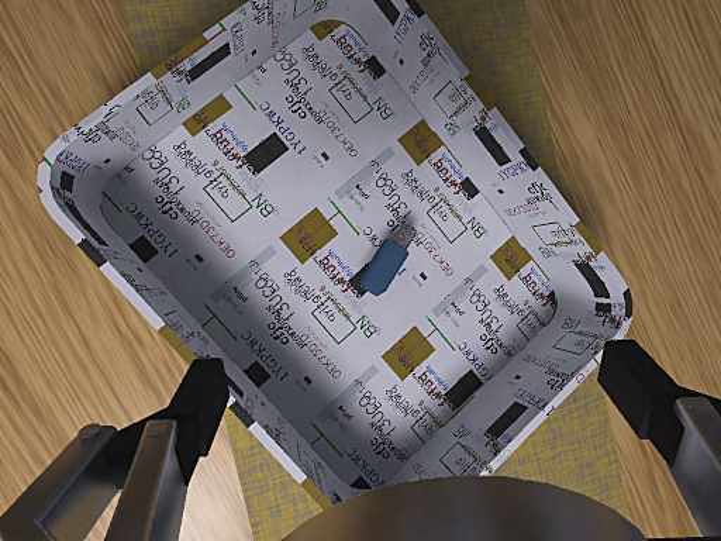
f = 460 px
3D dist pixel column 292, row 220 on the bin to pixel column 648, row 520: 34.1 centimeters.
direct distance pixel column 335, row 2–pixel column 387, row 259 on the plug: 15.6 centimeters.
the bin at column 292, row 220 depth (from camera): 28.9 centimeters.
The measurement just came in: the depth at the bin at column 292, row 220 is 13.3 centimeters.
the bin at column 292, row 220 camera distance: 13.3 centimeters.
